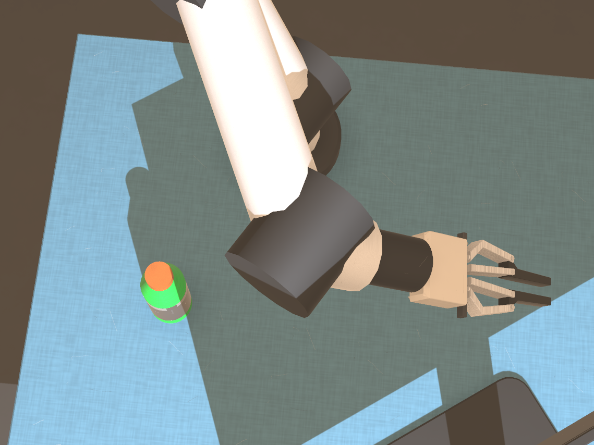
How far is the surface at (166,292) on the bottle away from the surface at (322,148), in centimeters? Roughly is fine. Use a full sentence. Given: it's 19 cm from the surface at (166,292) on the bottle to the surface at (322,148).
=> Taking depth into account, the surface at (166,292) on the bottle and the surface at (322,148) are 19 cm apart.
